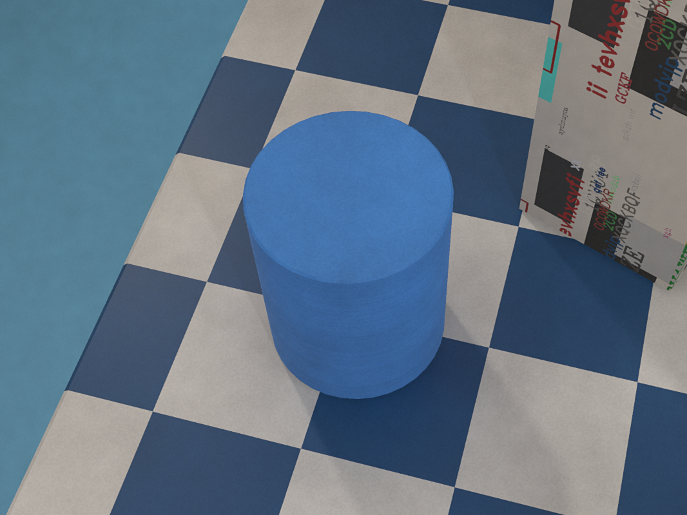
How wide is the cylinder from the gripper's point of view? 2.3 inches.
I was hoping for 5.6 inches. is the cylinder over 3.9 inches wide No.
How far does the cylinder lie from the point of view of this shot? 11.7 inches.
